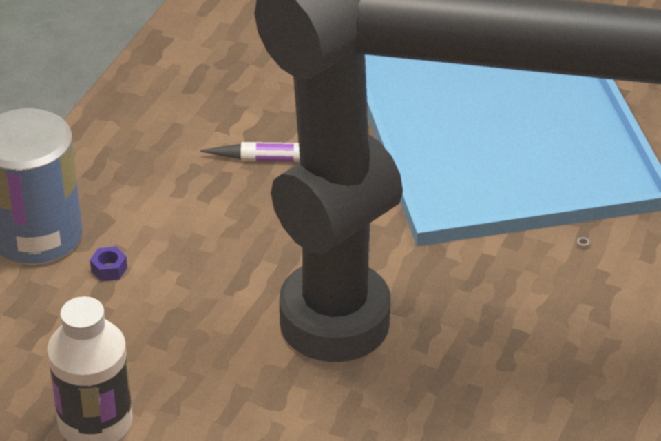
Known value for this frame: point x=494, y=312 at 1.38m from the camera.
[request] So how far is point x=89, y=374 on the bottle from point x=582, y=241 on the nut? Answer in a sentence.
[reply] The vector from point x=89, y=374 on the bottle to point x=582, y=241 on the nut has a length of 0.44m.
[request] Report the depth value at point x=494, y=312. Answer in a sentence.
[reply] The z-distance from the camera to point x=494, y=312 is 1.38m.
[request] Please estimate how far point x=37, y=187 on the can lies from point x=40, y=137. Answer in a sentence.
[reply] The 3D distance between point x=37, y=187 on the can and point x=40, y=137 comes to 0.04m.
